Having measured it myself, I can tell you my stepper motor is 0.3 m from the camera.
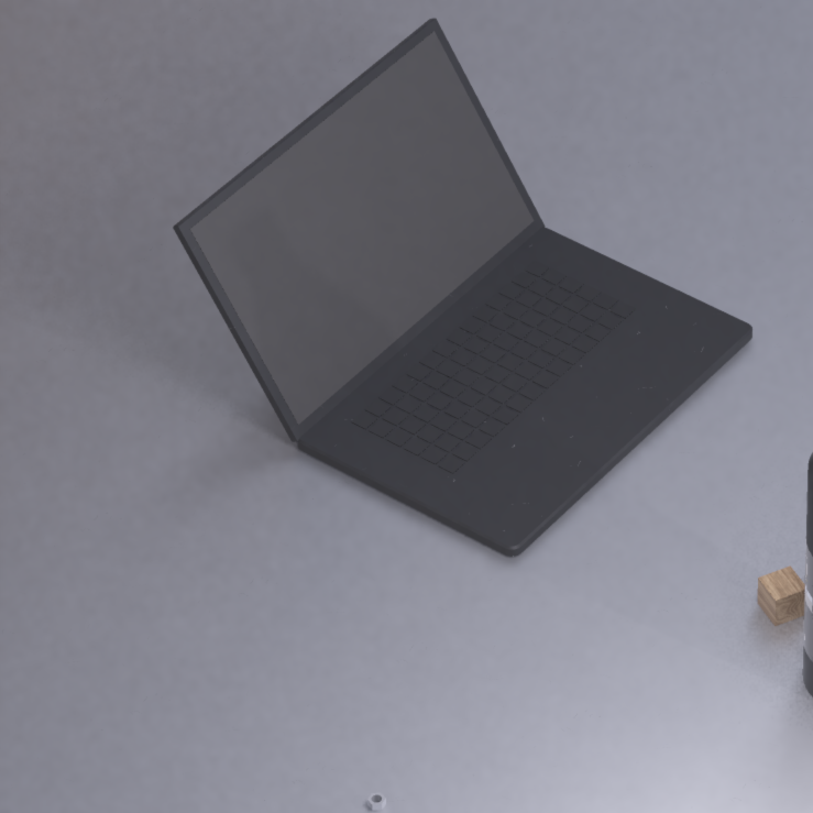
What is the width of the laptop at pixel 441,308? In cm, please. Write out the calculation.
Depth ~ 422.3 cm
Opposite edges: (289, 133), (605, 473)
Size in the image = sqrt((605 - 289)**2 + (473 - 133)**2) = 464 px
Focal length ~ 4930 px
Real size = depth * size in the image / focal length = 422.3 * 464 / 4930 = 39.7 cm
